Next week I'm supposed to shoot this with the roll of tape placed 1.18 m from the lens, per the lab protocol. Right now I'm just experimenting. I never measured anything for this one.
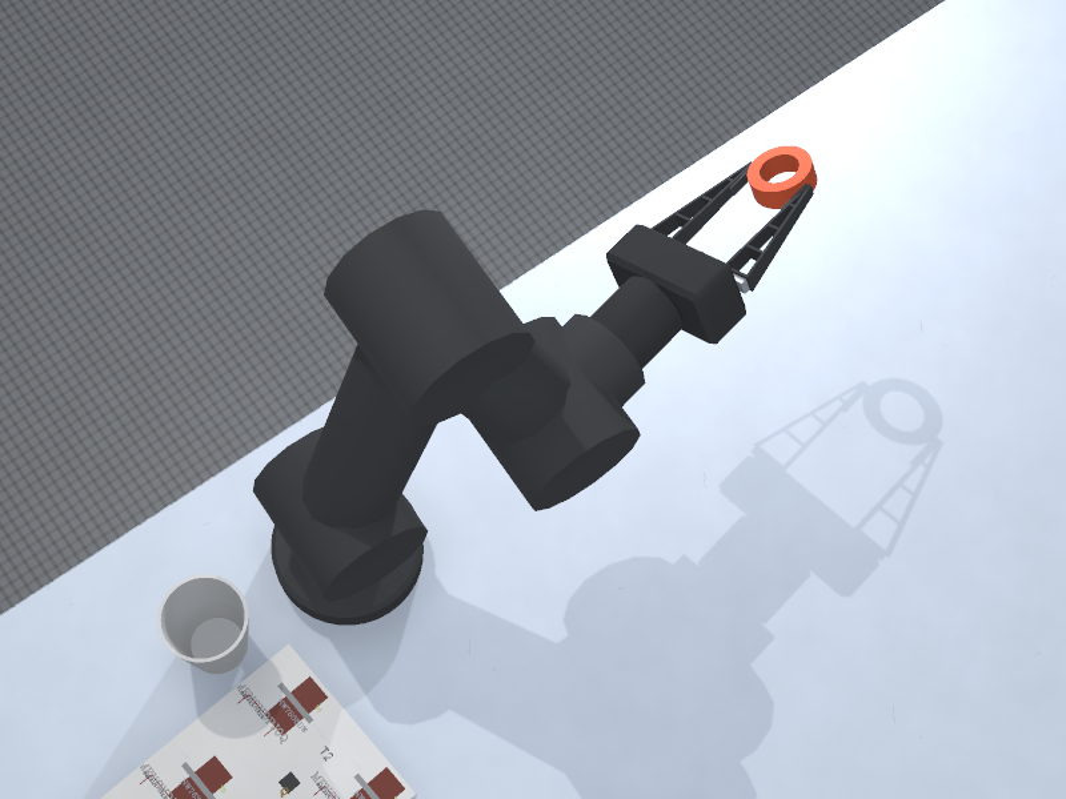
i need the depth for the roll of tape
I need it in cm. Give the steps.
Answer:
True size ≈ 4.9 cm
Endpoints: (752, 187), (812, 165)
Size in the image = √((812 - 752)² + (187 - 165)²) = 64 px
Focal length ≈ 1700 px
Distance from the camera = focal length · true size / size in the image = 1700 · 4.9 / 64 = 130.2 cm
